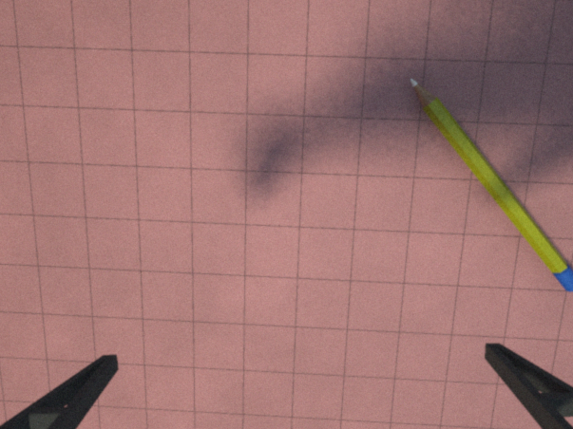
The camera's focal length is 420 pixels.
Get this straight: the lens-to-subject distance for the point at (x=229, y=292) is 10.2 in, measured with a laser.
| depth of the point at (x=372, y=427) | 10.8 in. |
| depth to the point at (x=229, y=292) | 10.2 in. |
